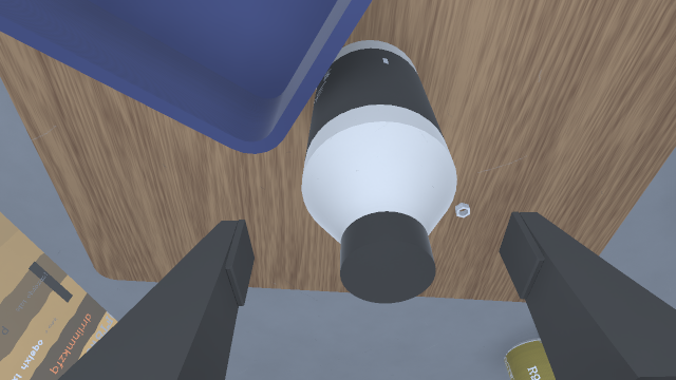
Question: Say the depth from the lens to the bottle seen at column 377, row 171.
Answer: 128 mm

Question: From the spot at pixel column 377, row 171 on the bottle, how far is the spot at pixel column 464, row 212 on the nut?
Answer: 179 mm

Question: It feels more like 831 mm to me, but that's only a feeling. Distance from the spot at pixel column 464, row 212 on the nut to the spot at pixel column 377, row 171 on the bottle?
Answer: 179 mm

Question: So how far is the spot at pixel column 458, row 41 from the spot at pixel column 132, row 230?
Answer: 277 mm

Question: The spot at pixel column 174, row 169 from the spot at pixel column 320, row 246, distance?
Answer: 127 mm

